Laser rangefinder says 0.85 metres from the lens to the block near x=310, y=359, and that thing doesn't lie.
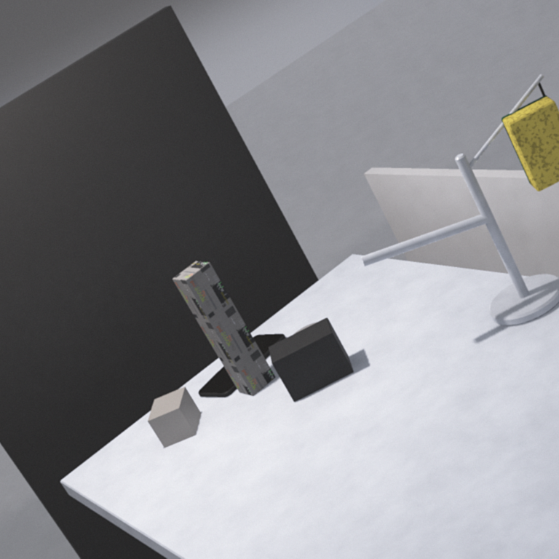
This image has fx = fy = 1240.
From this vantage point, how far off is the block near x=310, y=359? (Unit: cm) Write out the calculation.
Distance ≈ 85.0 cm (your figure)
No estimate is needed, so the answer is 85.0 cm.
